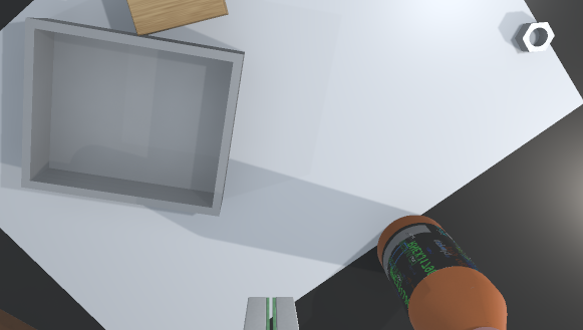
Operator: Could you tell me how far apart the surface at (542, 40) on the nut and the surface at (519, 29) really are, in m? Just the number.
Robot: 0.017
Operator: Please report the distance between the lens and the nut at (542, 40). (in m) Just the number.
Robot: 0.329
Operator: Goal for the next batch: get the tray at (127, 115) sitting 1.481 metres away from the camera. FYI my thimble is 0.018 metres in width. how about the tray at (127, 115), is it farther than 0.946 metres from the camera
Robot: no
